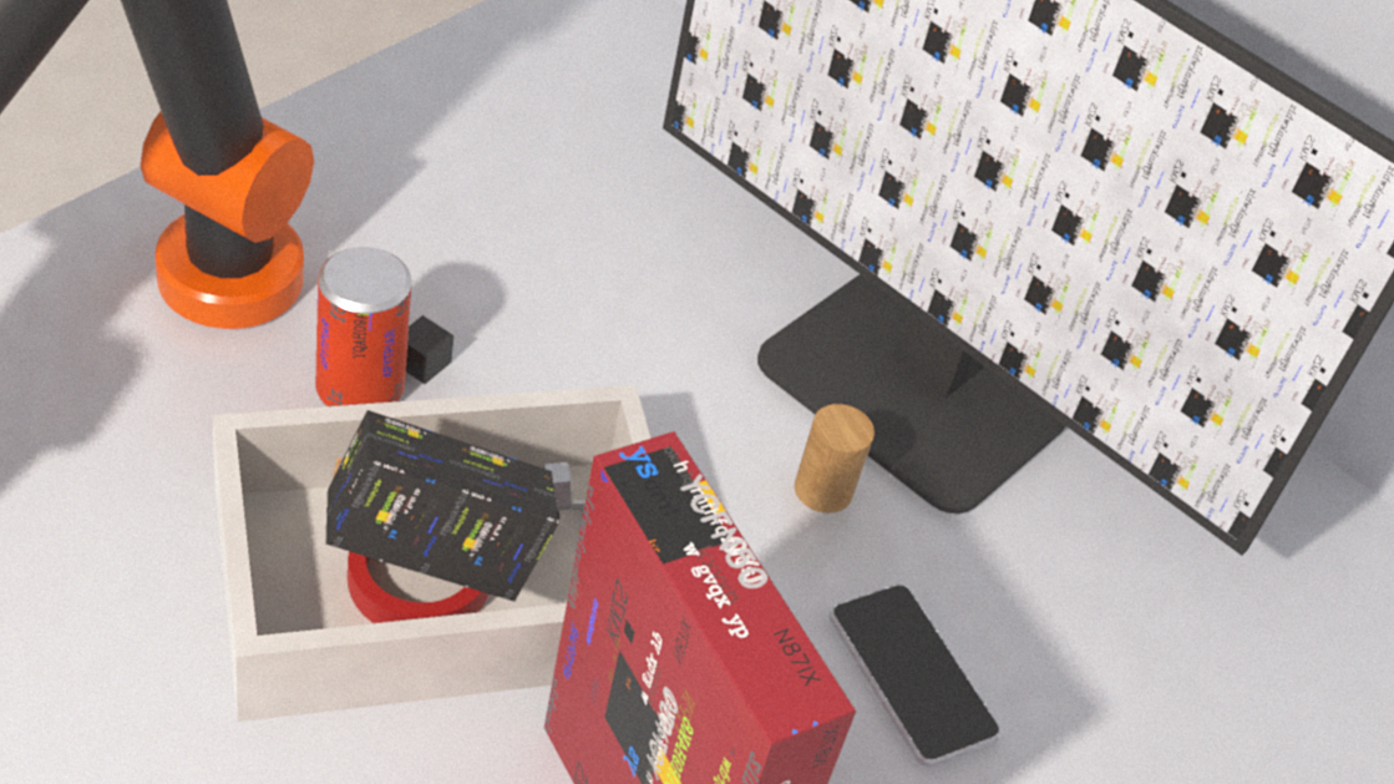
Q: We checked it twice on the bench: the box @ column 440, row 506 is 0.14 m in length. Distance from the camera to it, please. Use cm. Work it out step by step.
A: Physical span ≈ 14.0 cm (your figure)
Edge pixels: (337, 473), (546, 543)
Span in the image = sqrt((546 - 337)^2 + (543 - 473)^2) = 220 px
Focal length ≈ 1960 px
Depth = focal length * physical span / span in the image = 1960 * 14.0 / 220 = 124.7 cm
